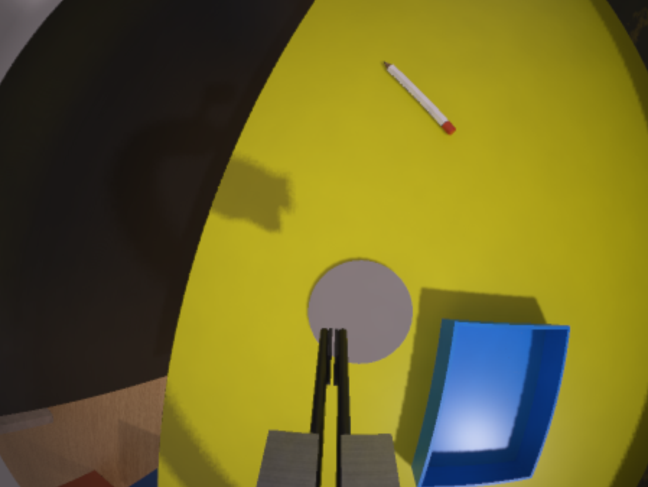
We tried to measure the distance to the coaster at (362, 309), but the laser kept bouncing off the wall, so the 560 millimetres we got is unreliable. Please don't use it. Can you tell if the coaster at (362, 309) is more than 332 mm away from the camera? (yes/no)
no
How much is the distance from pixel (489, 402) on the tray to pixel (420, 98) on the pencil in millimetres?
301 mm
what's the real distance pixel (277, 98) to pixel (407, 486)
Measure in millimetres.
424 mm
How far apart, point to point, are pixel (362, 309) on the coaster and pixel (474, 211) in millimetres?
134 mm
